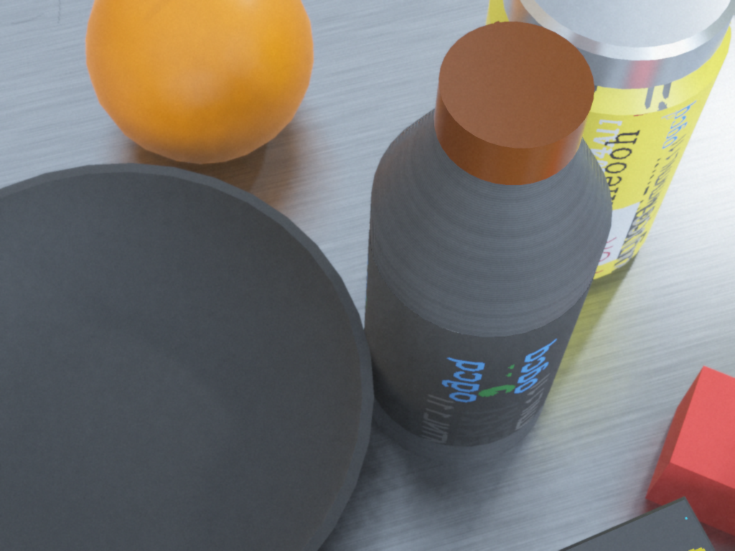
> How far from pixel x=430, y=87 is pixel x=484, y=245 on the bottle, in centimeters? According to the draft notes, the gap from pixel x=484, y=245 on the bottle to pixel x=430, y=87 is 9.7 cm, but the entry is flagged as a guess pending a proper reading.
16.7
